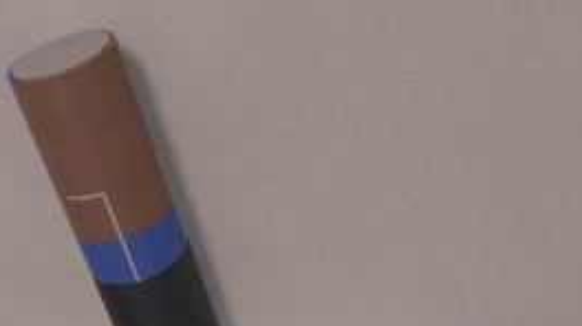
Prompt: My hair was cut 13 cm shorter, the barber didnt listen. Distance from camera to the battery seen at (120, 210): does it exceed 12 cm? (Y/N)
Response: Y.

